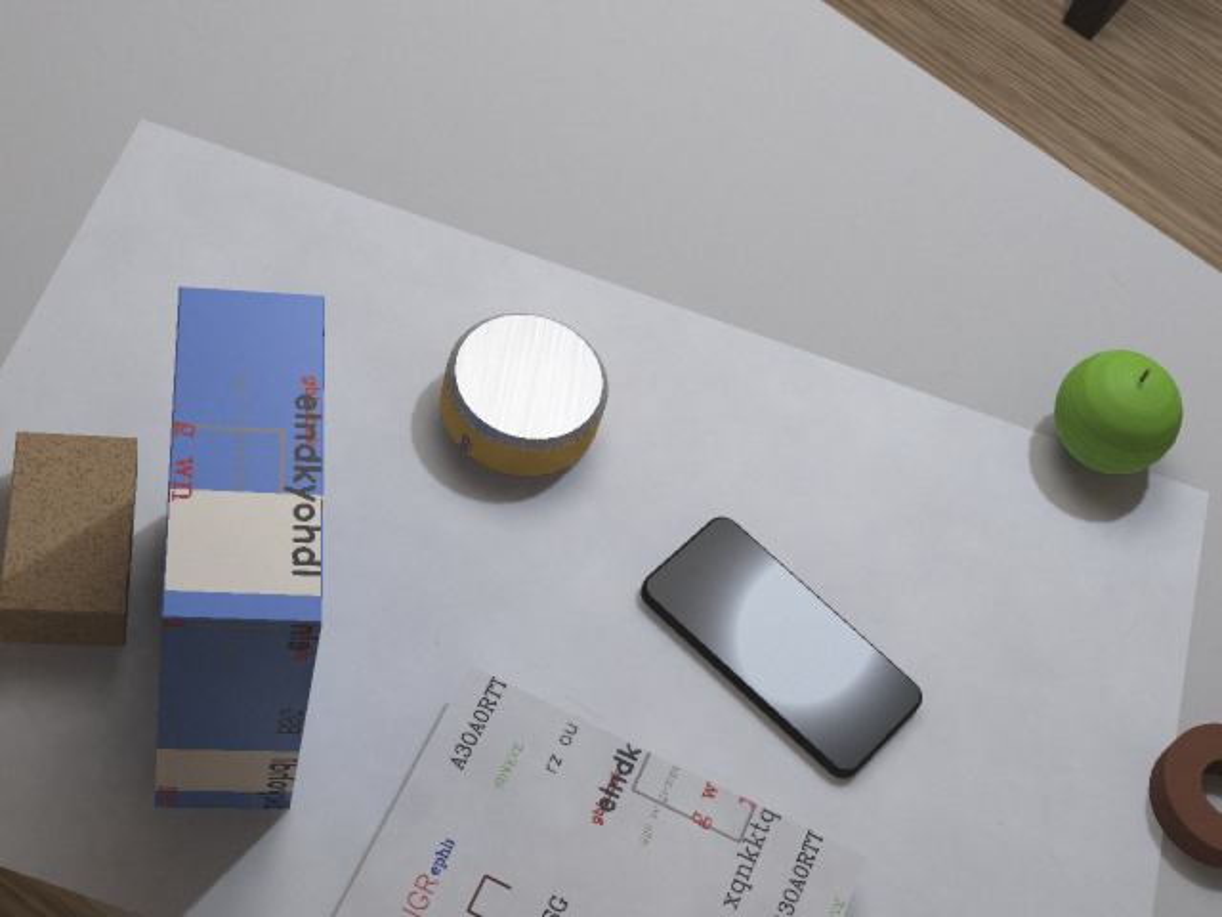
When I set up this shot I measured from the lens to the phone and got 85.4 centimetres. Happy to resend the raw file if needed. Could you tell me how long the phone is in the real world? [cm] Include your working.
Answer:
Depth ≈ 85.4 cm (as stated)
Endpoints: (679, 550), (885, 740)
Apparent span = √((885 - 679)² + (740 - 550)²) = 280 px
Focal length ≈ 2090 px
Real span = depth · apparent span / focal length = 85.4 · 280 / 2090 = 11.4 cm
